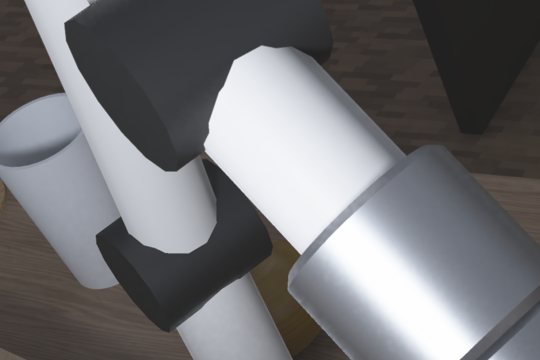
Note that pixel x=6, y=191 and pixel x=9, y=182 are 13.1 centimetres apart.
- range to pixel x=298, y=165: 34.9 centimetres
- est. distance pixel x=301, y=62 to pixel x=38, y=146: 42 centimetres
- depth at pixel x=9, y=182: 72.8 centimetres
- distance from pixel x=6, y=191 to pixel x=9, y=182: 13.1 centimetres
